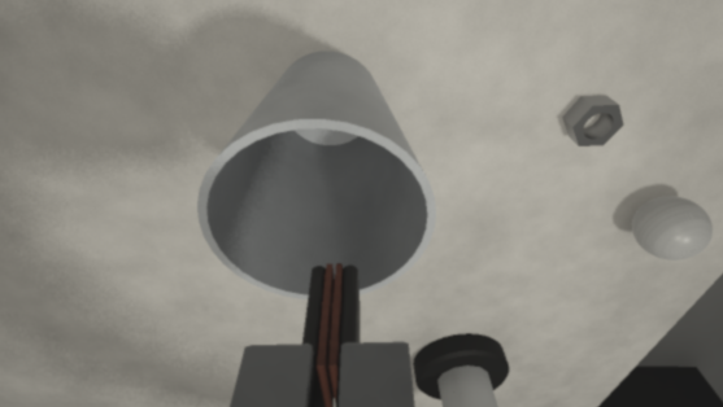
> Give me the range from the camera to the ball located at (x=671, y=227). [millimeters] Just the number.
241
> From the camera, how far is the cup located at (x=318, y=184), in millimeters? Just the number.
205
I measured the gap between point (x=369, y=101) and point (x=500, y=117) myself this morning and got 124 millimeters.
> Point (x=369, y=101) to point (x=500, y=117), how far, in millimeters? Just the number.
124
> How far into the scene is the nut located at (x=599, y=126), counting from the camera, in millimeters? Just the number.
241
